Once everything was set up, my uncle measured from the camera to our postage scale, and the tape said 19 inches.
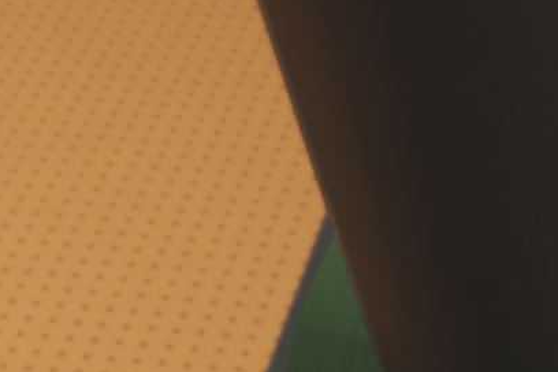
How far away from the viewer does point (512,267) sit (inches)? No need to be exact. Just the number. 17
